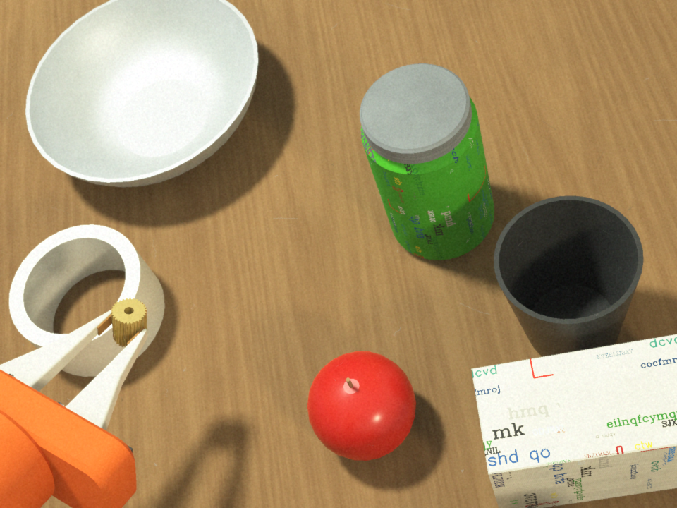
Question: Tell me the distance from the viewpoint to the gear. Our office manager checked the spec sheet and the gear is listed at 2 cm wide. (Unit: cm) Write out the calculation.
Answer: Actual span ≈ 2.0 cm (from the question)
Edge pixels: (112, 323), (146, 321)
Apparent span = √((146 - 112)² + (323 - 321)²) = 34 px
Focal length ≈ 1090 px
Depth = focal length × actual span / apparent span = 1090 × 2.0 / 34 = 64.1 cm
